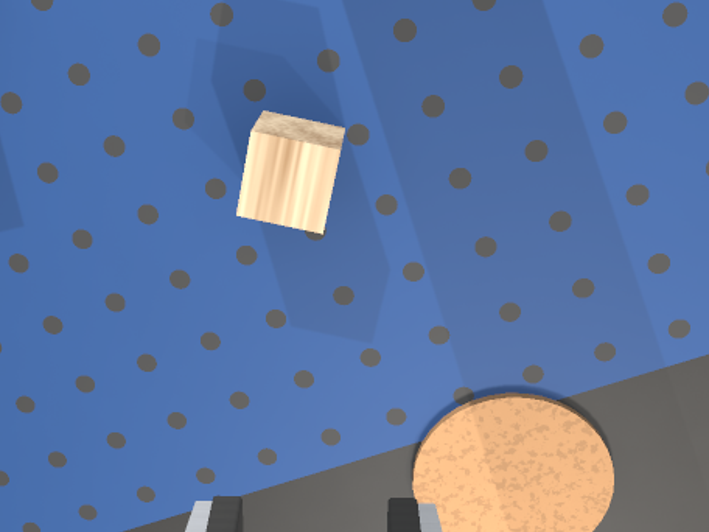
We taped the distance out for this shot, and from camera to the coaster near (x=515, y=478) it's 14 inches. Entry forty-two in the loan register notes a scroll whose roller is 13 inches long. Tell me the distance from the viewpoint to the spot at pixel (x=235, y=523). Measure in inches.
5.3 inches.

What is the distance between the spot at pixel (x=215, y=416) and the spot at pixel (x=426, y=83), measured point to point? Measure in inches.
6.1 inches.

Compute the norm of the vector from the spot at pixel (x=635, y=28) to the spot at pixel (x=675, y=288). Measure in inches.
3.7 inches.

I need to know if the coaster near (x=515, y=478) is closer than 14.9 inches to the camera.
Yes.

